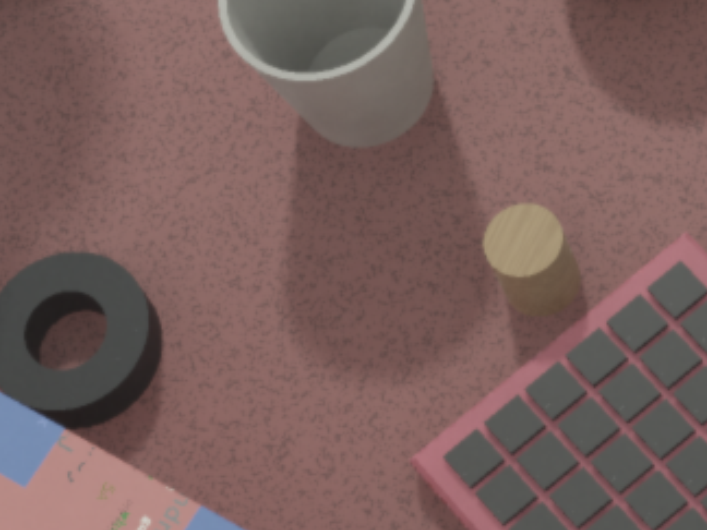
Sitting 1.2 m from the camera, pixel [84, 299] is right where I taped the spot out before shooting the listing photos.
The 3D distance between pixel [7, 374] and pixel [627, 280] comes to 0.2 m.
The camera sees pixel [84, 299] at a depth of 1.2 m.
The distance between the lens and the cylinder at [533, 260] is 1.1 m.
